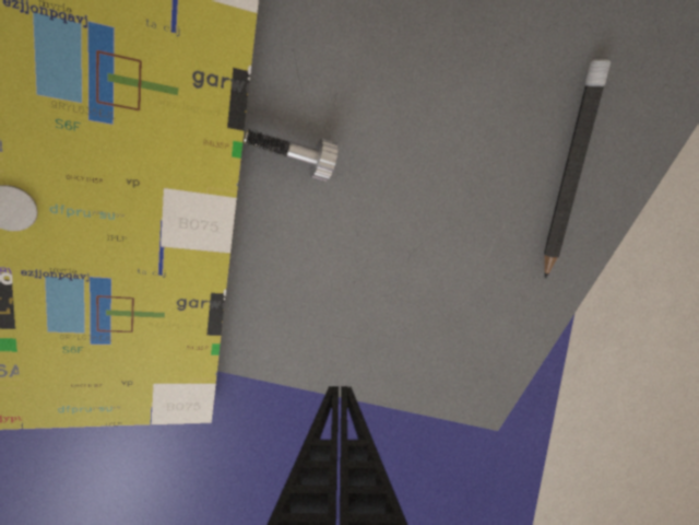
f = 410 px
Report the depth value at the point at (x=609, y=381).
138.2 cm

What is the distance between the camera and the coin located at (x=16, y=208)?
17.2 cm

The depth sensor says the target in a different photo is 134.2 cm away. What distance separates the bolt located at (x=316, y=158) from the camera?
19.7 cm

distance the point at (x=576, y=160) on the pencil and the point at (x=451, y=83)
9.2 cm

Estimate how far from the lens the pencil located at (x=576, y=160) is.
24.4 cm

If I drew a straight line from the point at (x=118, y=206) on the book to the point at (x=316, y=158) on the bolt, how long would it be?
9.2 cm

